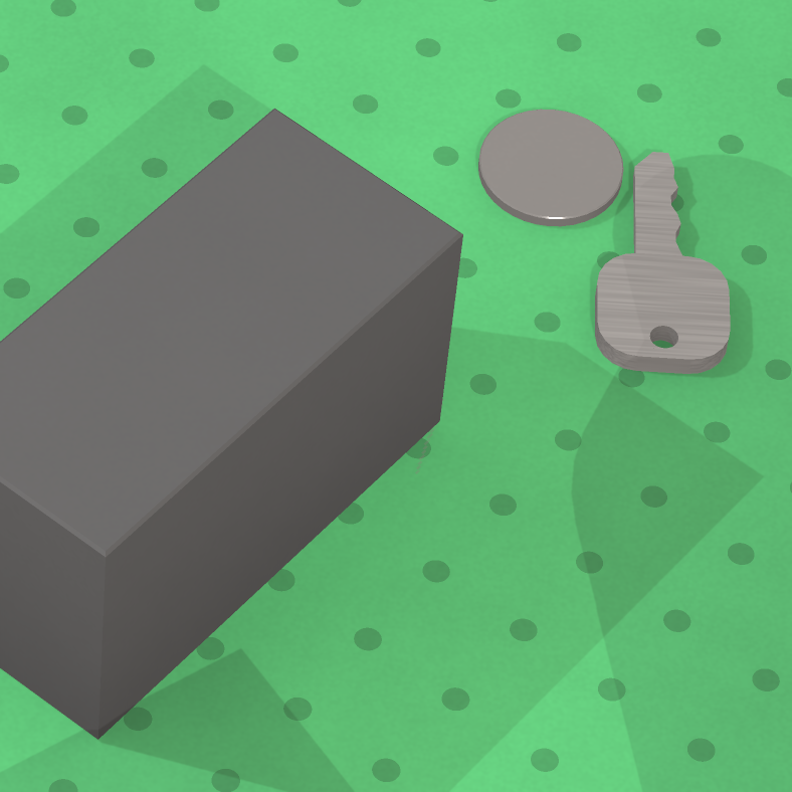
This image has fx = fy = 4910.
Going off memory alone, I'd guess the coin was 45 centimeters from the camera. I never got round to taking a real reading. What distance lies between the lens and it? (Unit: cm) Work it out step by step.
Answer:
Real size ≈ 2.1 cm
Edge pixels: (478, 167), (622, 167)
Apparent size = 622 - 478 = 144 px
Distance = focal length · real size / apparent size = 4910 · 2.1 / 144 = 71.6 cm
